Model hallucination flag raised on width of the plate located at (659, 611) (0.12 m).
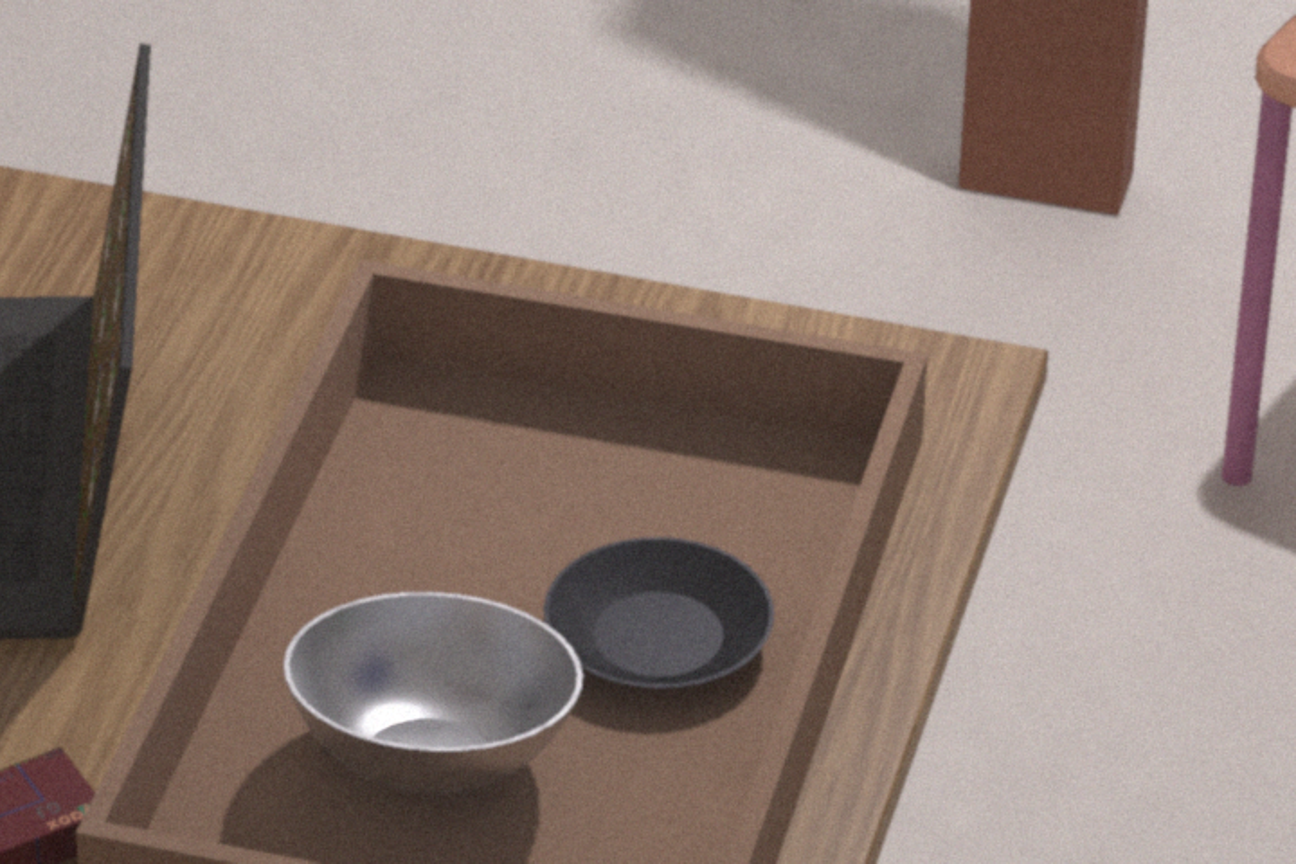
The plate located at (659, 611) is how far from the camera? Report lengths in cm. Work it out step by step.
True span ≈ 14.9 cm
Opposite edges: (544, 612), (773, 612)
Apparent span = 773 − 544 = 229 px
Focal length ≈ 5400 px
Depth = focal length × true span / apparent span = 5400 × 14.9 / 229 = 351.4 cm
